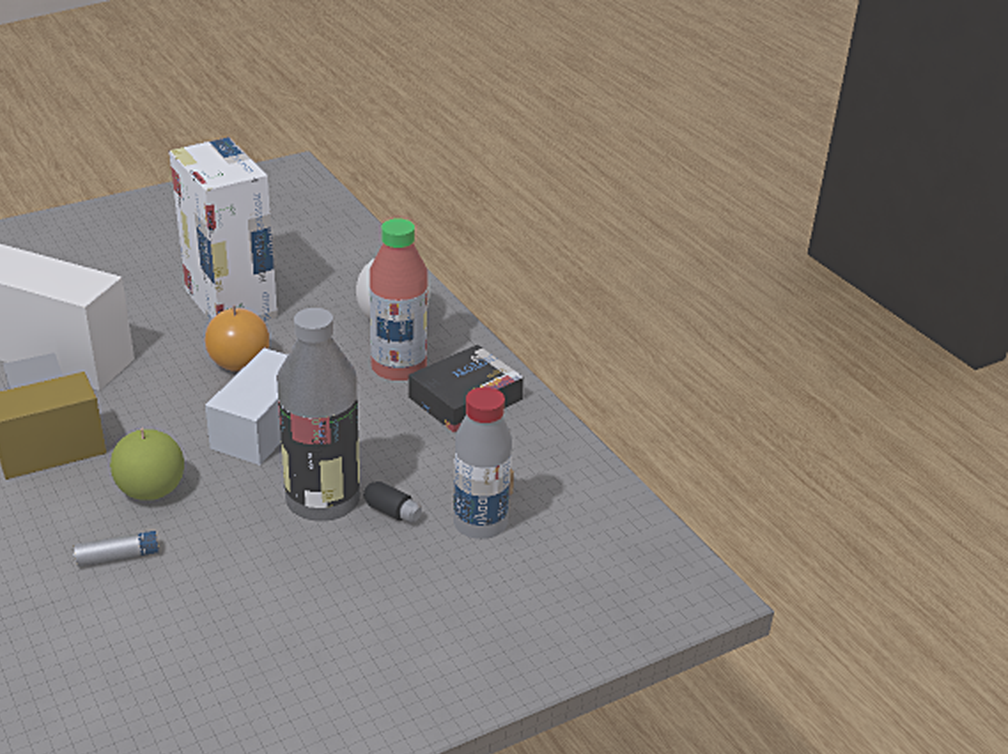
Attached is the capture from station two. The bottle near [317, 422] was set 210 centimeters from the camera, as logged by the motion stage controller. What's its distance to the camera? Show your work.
Distance from the camera = 210.0 cm (as stated)
So the depth is 210.0 cm.
